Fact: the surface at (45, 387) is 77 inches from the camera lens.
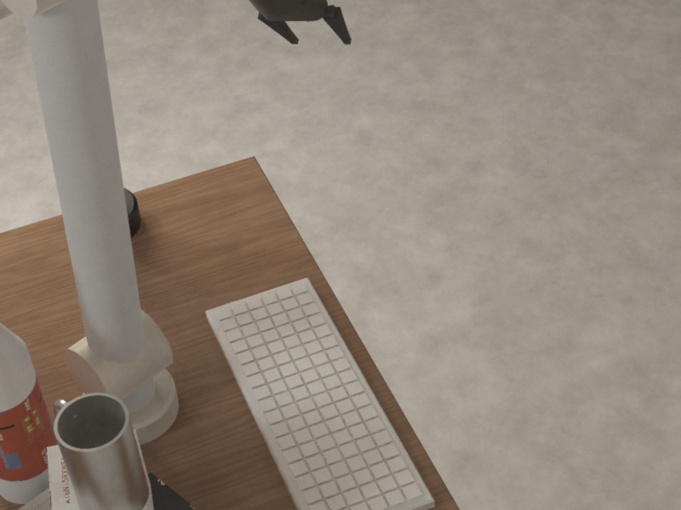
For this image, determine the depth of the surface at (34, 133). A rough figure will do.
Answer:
146 inches
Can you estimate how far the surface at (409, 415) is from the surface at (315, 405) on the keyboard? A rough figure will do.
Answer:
41 inches
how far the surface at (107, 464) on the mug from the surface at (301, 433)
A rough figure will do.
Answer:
16 inches
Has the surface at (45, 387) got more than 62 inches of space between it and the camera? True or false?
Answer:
true
